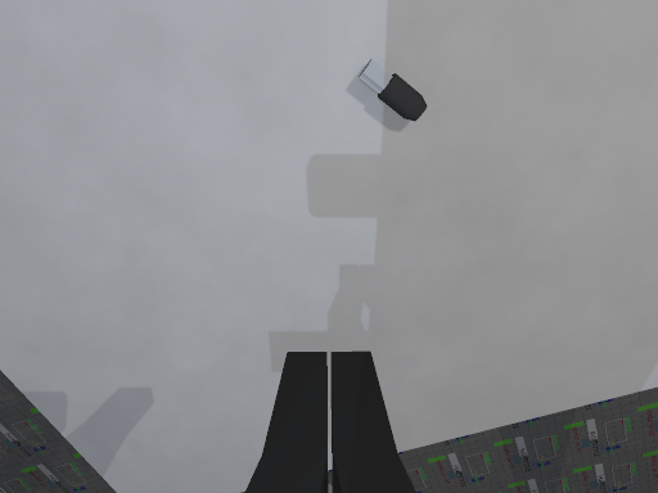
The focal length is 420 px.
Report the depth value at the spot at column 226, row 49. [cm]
The camera is 23.8 cm from the spot at column 226, row 49.
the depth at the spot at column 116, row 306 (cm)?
31.5 cm, roughly.
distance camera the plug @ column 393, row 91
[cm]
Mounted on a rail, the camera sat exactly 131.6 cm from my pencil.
Maybe 23.3 cm.
